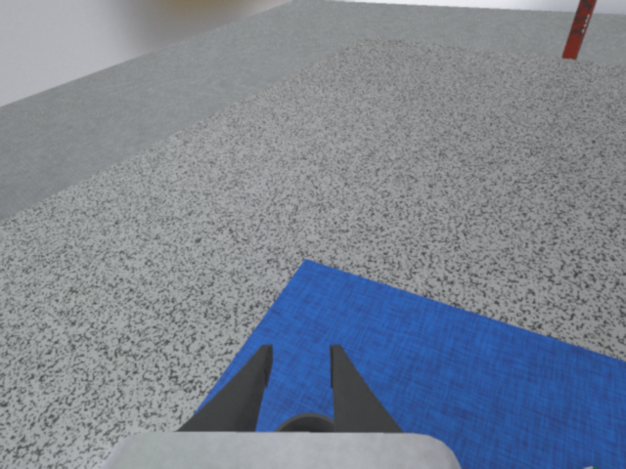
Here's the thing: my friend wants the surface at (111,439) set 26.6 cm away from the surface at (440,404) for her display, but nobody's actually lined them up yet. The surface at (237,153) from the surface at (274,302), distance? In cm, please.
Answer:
Around 41.6 cm.
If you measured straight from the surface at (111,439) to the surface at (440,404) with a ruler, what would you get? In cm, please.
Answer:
Around 33.7 cm.
